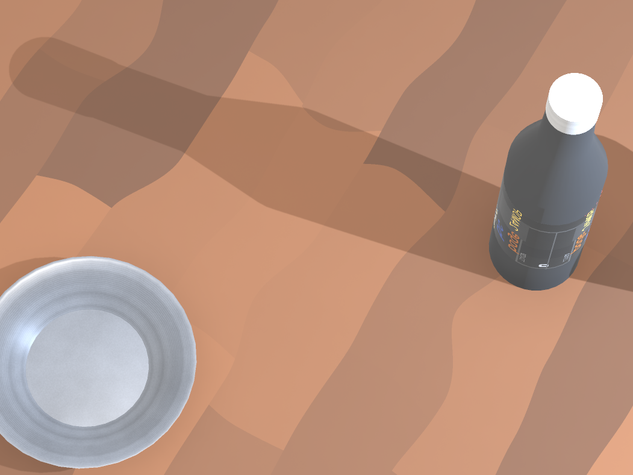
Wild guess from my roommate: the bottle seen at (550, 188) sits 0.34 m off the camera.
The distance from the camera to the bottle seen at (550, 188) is 1.27 m.
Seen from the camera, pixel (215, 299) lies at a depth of 1.41 m.
